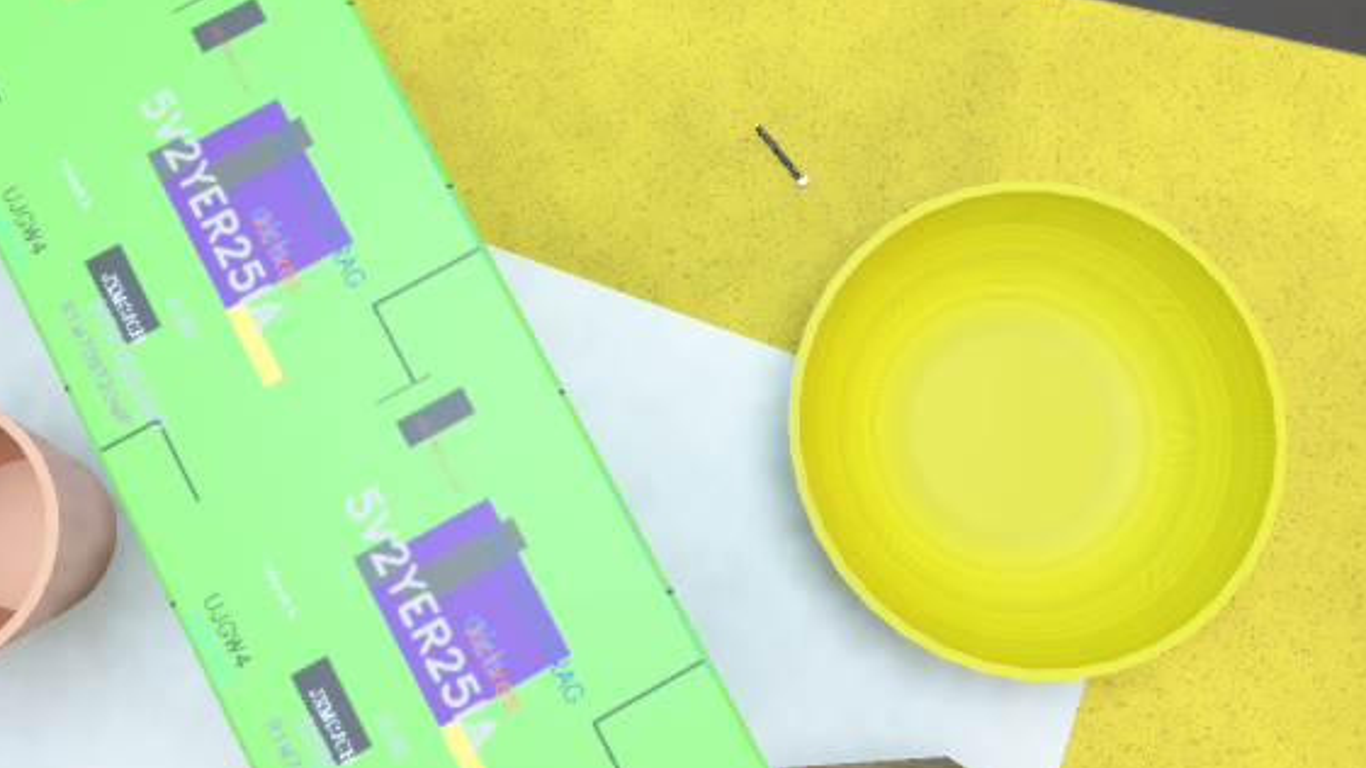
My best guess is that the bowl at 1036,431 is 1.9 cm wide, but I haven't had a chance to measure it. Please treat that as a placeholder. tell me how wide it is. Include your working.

Distance from the camera ≈ 45.6 cm
Edge pixels: (857, 250), (1216, 610)
Size in pixels = √((1216 − 857)² + (610 − 250)²) = 508 px
Focal length ≈ 1620 px
Real size = distance from the camera × size in pixels / focal length = 45.6 × 508 / 1620 = 14.3 cm
